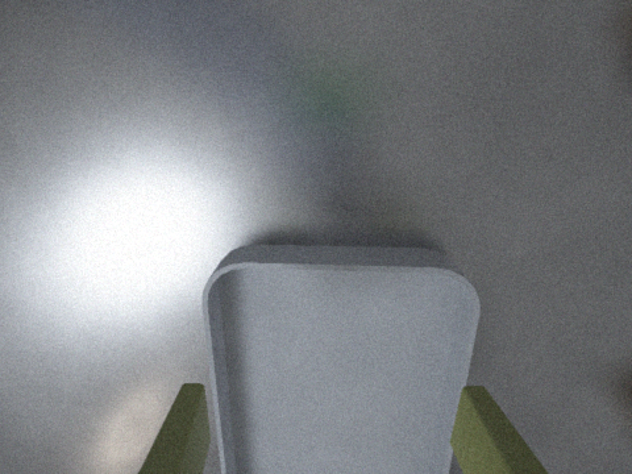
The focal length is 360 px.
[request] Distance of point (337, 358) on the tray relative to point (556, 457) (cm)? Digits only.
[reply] 11.7
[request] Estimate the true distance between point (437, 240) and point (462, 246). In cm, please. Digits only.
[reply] 1
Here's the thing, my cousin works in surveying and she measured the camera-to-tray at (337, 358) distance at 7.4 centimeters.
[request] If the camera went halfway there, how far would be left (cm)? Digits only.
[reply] 3.7
